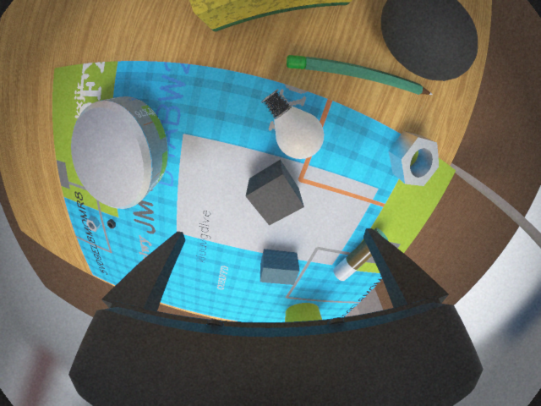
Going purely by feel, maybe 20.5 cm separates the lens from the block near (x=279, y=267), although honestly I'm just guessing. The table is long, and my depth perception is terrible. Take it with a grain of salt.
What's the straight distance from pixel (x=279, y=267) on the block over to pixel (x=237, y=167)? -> 9.4 cm
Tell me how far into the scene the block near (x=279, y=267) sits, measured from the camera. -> 17.6 cm
